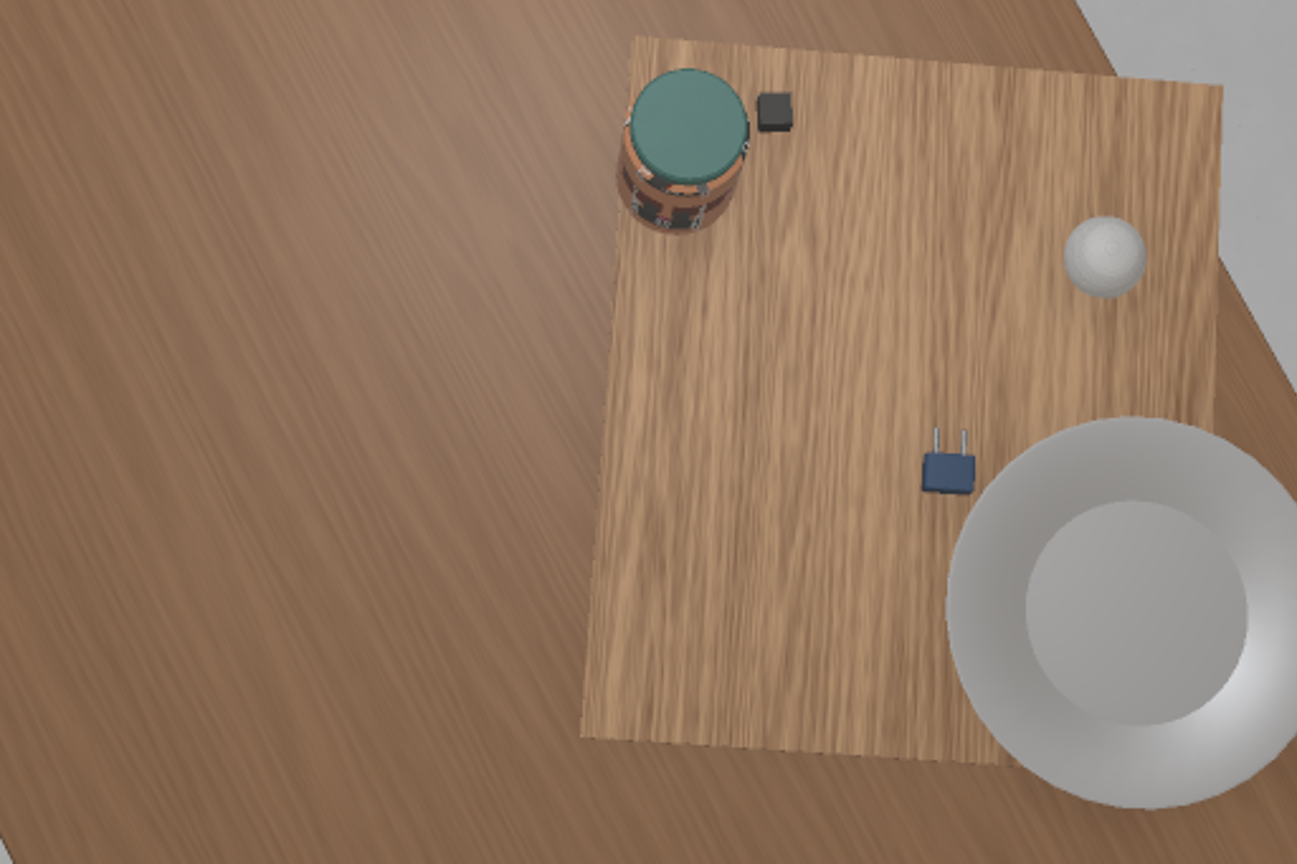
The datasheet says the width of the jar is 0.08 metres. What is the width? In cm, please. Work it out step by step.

Physical size = 8.0 cm (from the question)
Answer: 8.0 cm
